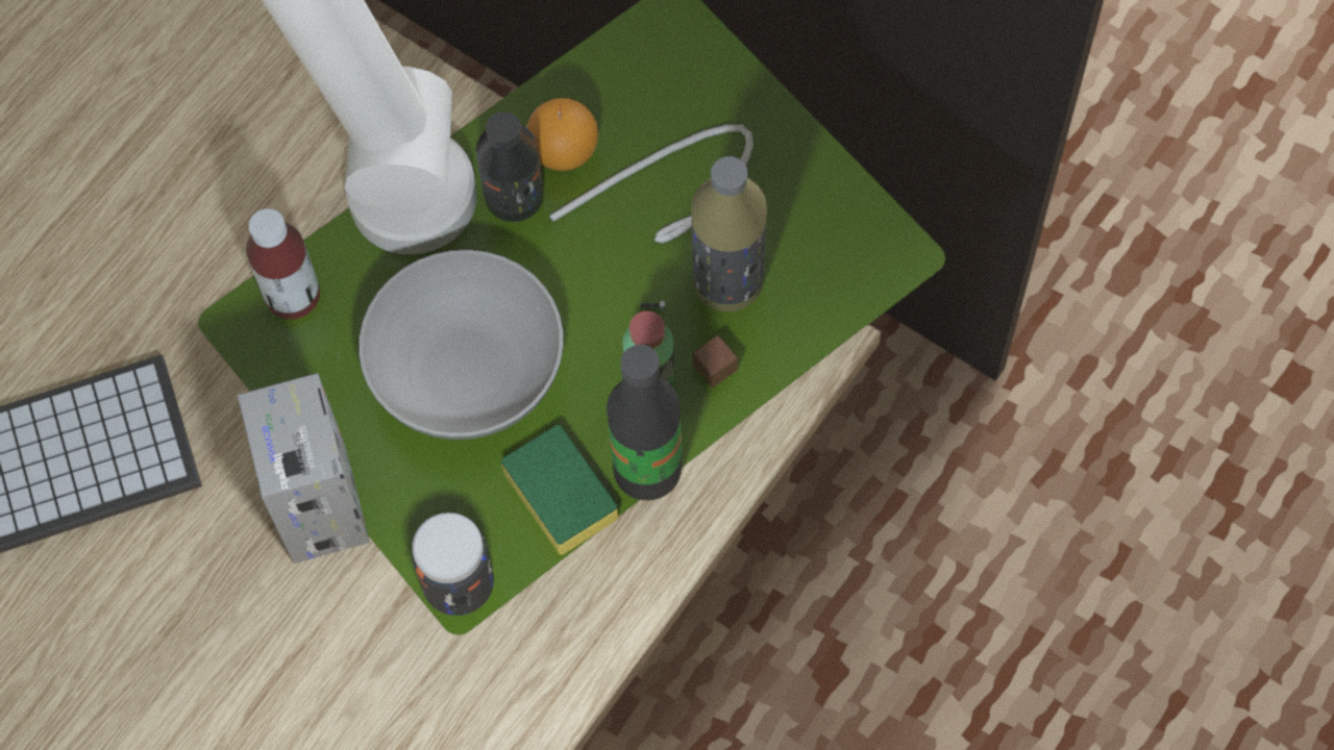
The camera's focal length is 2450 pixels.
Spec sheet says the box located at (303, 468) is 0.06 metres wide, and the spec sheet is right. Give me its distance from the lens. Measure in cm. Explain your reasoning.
Physical span ≈ 6.0 cm, as given
Edges: (258, 481), (347, 457)
Apparent span = √((347 - 258)² + (481 - 457)²) = 92 px
Depth = focal length × physical span / apparent span = 2450 × 6.0 / 92 = 159.8 cm
